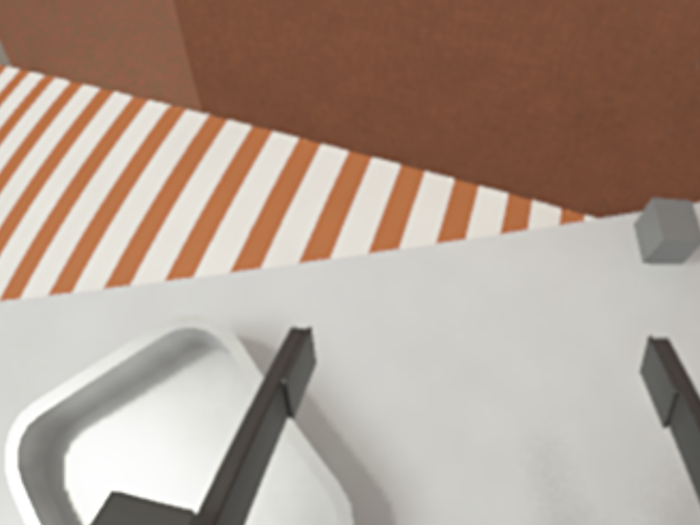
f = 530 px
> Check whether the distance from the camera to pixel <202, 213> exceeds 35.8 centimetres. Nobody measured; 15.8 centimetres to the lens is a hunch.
No.
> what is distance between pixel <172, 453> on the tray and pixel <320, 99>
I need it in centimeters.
About 58.1 centimetres.
